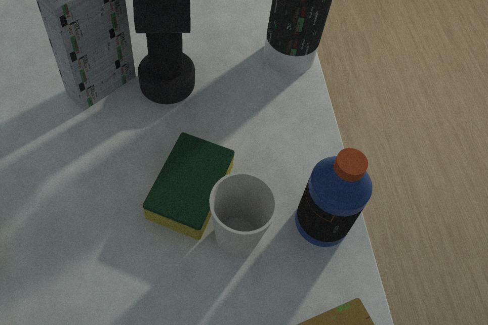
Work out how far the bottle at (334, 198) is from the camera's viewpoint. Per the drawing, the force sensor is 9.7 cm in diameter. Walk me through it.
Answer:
Physical size ≈ 5.9 cm
Opposite edges: (307, 183), (362, 210)
Apparent size = √((362 − 307)² + (210 − 183)²) = 61 px
Focal length ≈ 500 px
Depth = focal length × physical size / apparent size = 500 × 5.9 / 61 = 48.4 cm
